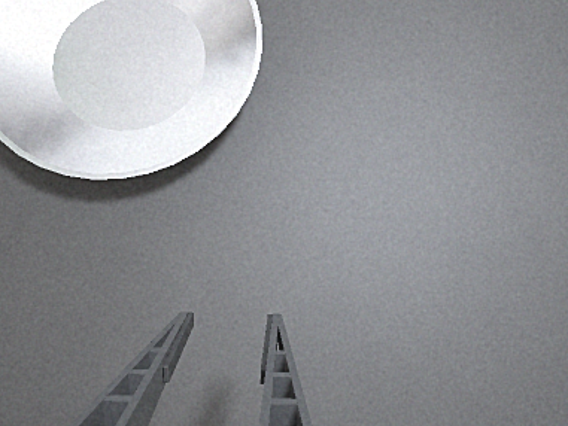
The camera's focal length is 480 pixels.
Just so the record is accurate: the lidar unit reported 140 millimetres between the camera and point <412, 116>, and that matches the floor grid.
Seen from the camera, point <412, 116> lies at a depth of 140 millimetres.
